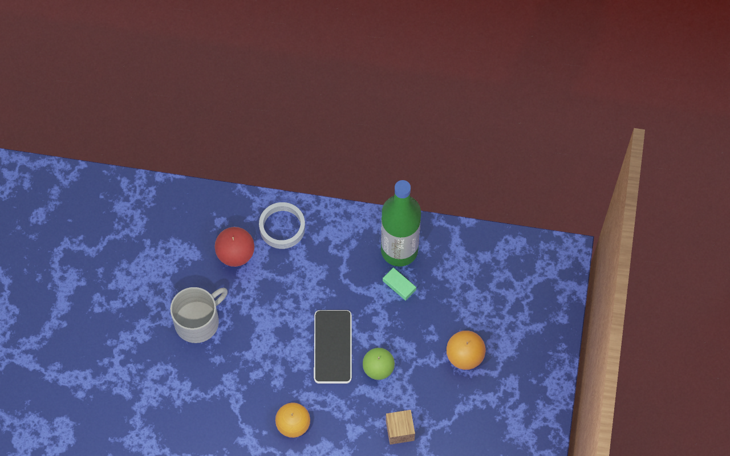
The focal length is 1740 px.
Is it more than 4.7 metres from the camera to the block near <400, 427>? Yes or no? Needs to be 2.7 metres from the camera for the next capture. No.
